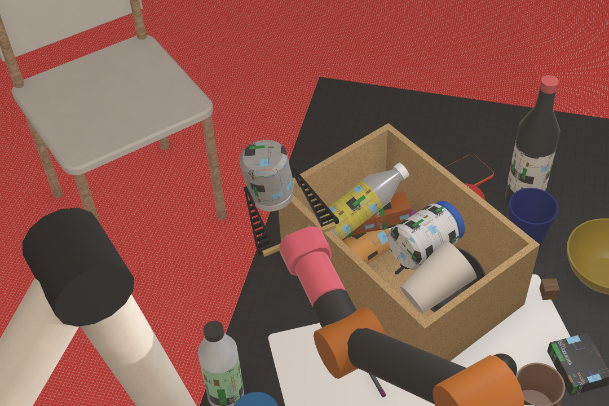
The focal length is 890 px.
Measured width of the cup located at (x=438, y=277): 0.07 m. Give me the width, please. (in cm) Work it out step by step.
Real size = 7.0 cm (given)
No estimate is needed, so the answer is 7.0 cm.
